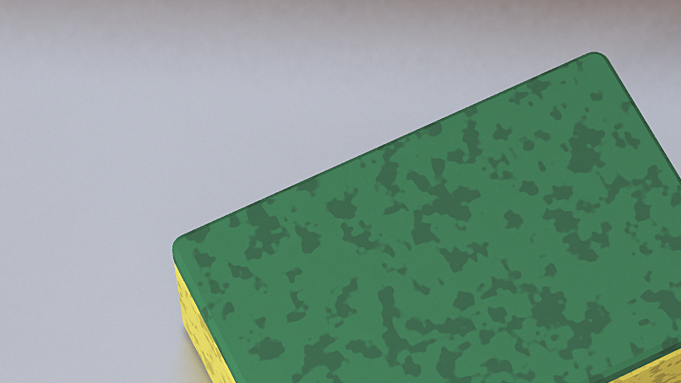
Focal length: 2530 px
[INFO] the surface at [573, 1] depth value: 525 mm
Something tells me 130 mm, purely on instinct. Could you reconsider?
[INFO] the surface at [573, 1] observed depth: 525 mm
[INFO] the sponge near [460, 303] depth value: 456 mm
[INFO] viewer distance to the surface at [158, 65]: 518 mm
